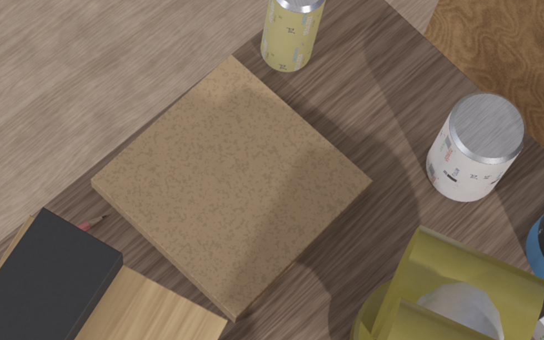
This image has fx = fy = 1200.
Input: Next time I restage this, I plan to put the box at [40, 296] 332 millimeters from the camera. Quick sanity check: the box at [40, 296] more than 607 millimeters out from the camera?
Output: yes
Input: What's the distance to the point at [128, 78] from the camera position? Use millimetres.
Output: 2062 millimeters
